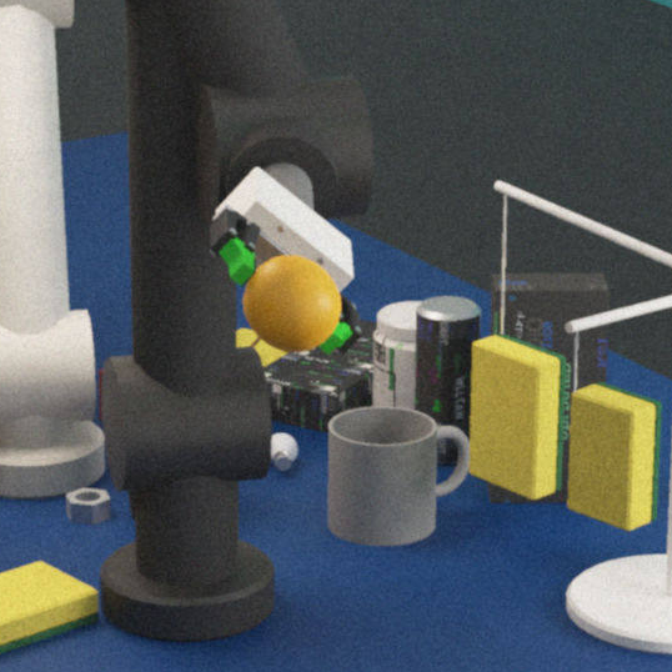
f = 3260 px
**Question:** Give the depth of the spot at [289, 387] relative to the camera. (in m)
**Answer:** 2.79

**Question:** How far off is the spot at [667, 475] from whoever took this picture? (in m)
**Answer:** 2.69

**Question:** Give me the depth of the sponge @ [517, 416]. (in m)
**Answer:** 2.46

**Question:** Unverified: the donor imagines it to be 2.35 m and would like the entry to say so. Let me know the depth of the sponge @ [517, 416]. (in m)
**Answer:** 2.46

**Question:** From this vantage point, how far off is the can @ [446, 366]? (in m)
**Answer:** 2.68

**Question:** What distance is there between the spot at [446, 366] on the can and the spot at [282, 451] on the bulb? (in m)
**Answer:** 0.15

